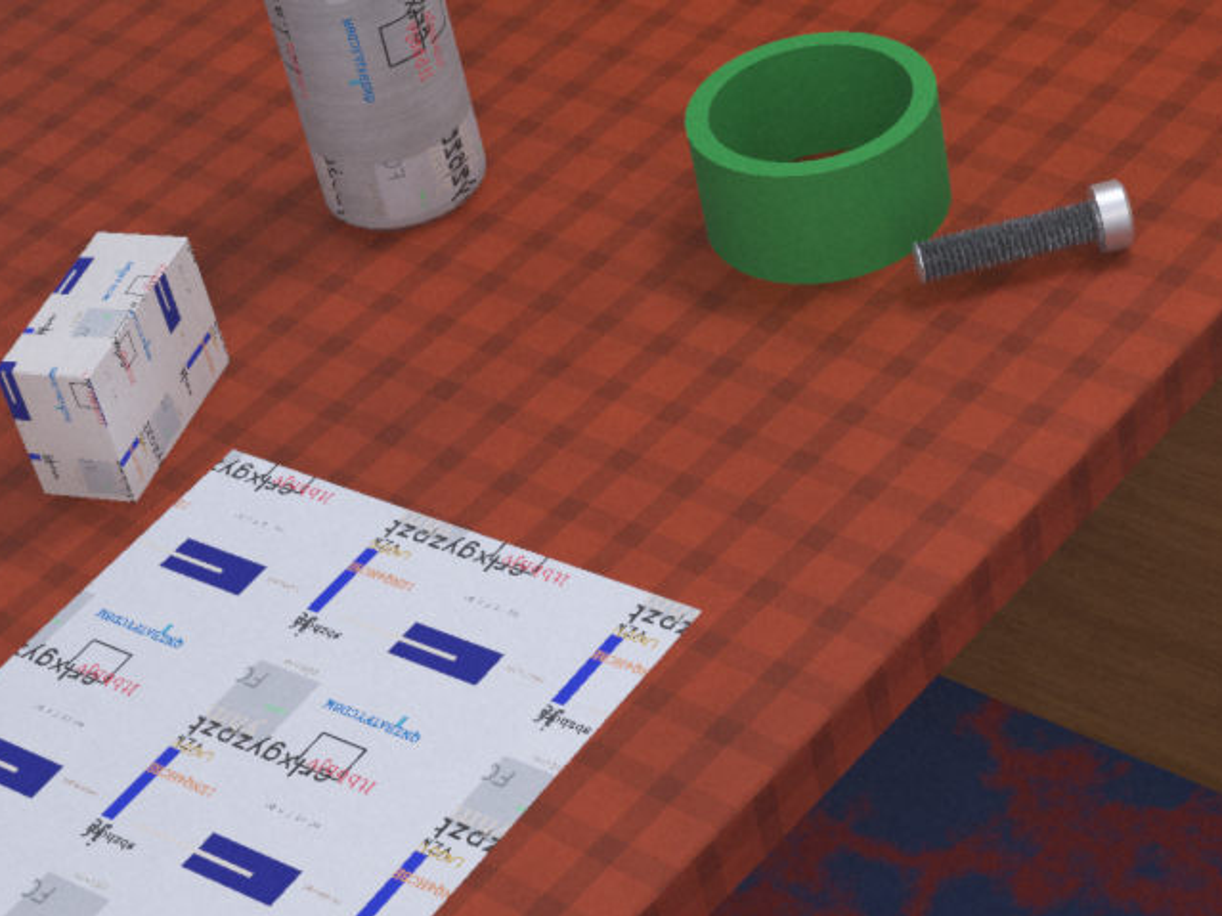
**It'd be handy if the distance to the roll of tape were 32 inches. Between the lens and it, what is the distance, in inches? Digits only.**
45.1

